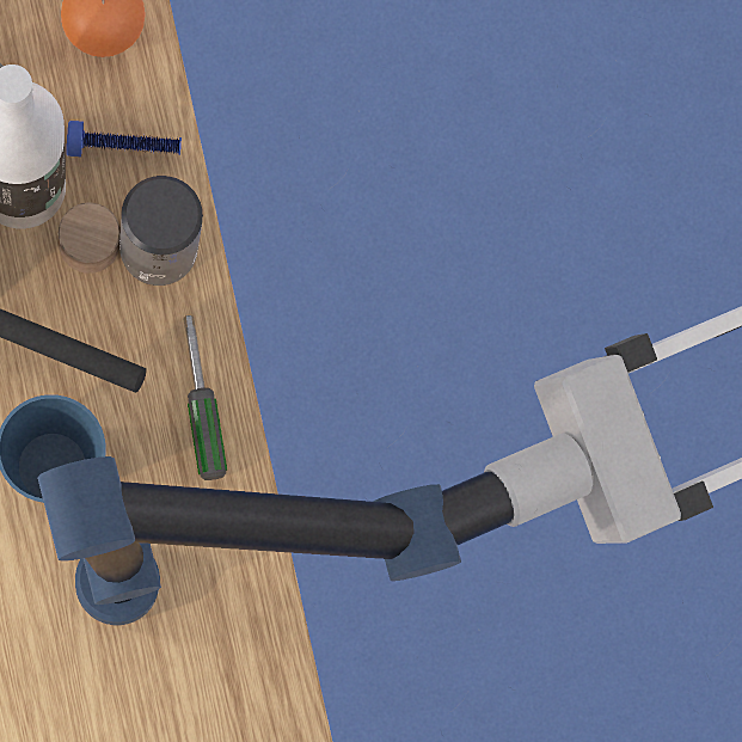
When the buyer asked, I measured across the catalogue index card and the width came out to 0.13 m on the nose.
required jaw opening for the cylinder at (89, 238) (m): 0.05
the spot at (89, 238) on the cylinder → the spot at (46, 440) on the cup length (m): 0.17
